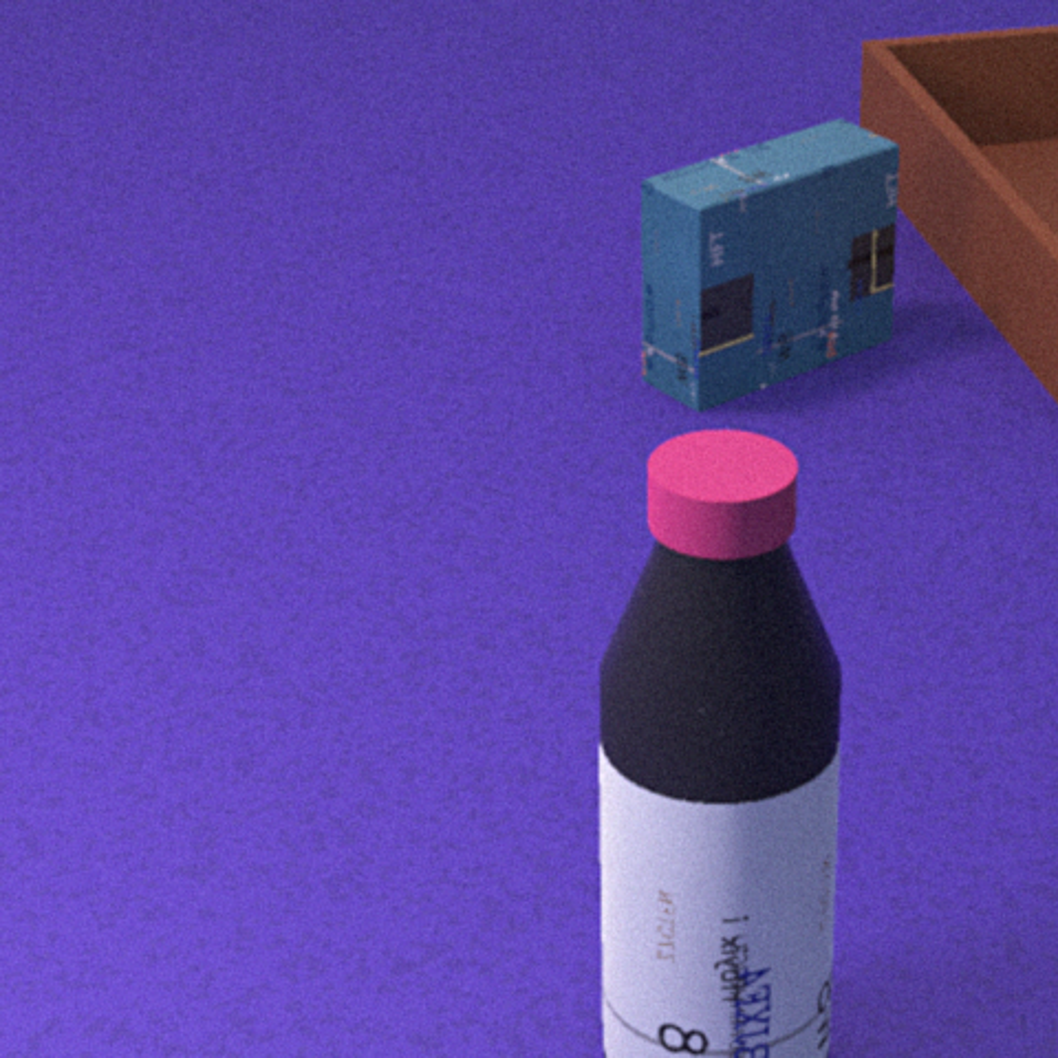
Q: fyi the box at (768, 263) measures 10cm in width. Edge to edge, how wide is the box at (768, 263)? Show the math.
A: Real size ≈ 10.0 cm (your figure)
No estimate is needed, so the answer is 10.0 cm.
